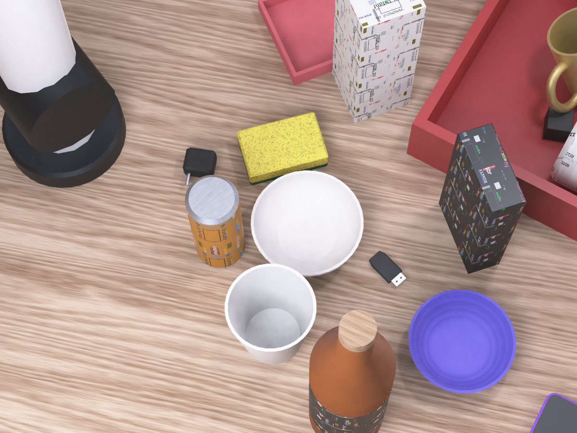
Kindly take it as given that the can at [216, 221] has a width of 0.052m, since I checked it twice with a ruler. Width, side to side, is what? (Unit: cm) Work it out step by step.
Physical size = 5.2 cm, as given
There's nothing to calculate: the width is 5.2 cm.
